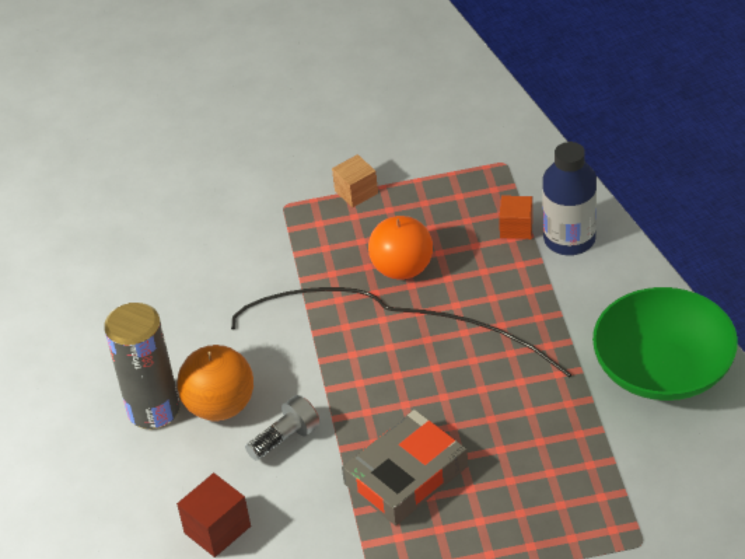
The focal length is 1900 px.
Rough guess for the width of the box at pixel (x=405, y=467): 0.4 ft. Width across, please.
Roughly 0.3 ft

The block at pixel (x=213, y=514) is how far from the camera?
Roughly 5.7 ft

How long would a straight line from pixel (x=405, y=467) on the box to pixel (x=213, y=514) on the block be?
Roughly 0.6 ft

